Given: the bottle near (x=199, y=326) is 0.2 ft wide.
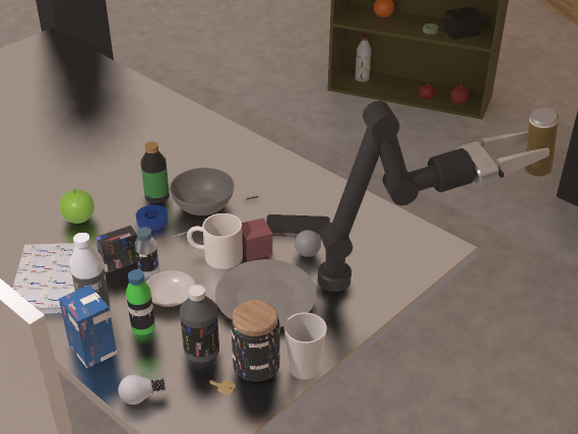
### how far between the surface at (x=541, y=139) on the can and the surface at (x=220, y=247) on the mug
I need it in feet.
I get 1.9 ft.

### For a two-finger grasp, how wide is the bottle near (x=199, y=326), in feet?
0.2 ft, as you mentioned.

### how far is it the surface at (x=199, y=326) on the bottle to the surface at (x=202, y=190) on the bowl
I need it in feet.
It comes to 1.6 ft.

